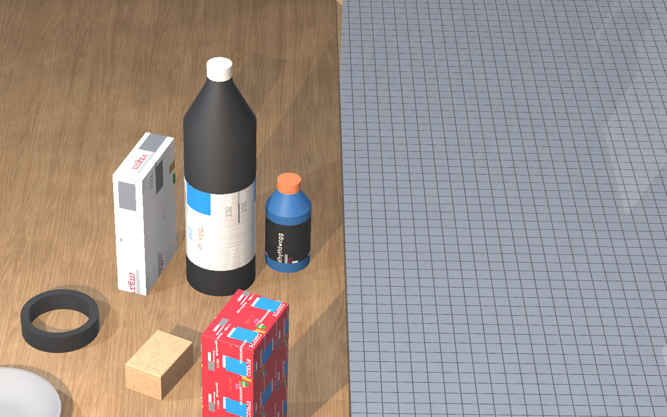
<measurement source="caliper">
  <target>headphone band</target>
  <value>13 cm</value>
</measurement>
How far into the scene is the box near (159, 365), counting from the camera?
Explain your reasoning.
Actual span ≈ 8.3 cm
Endpoints: (136, 390), (182, 338)
Apparent span = √((182 - 136)² + (390 - 338)²) = 69 px
Focal length ≈ 1740 px
Depth = focal length × actual span / apparent span = 1740 × 8.3 / 69 = 209.3 cm
